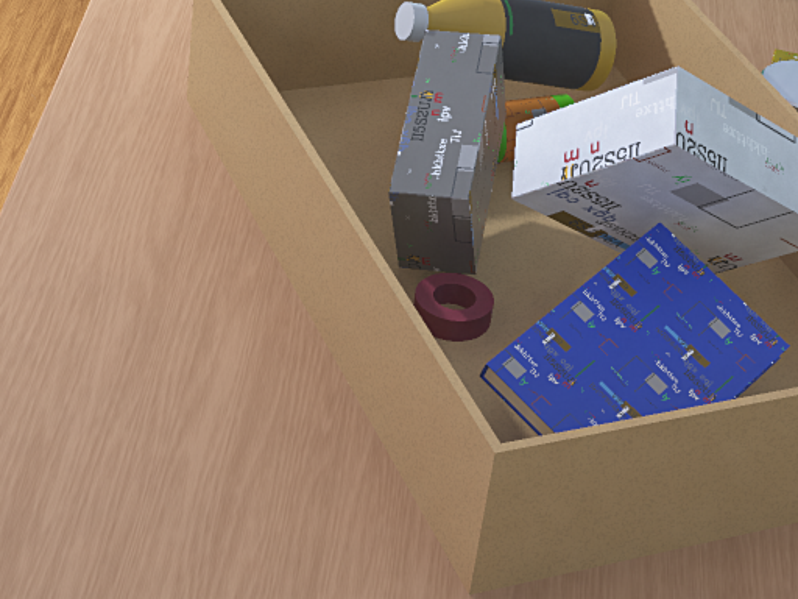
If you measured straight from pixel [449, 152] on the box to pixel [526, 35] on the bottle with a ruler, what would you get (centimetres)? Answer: 16
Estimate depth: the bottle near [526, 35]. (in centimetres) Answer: 169
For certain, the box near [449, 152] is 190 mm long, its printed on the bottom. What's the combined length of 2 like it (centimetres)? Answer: 38
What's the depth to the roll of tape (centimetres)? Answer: 163
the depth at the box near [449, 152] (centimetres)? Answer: 161
